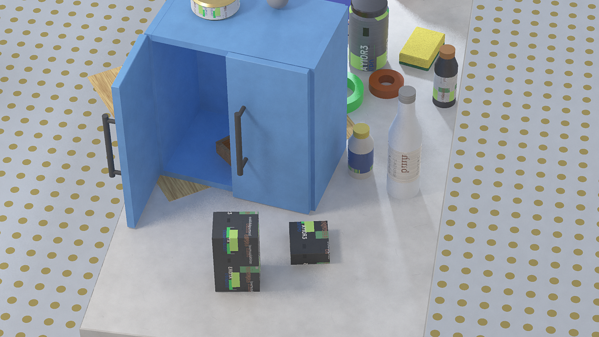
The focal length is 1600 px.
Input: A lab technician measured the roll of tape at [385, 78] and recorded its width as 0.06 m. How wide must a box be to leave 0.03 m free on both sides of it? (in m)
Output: 0.12 m.
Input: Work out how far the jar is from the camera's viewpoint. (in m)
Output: 2.77 m.
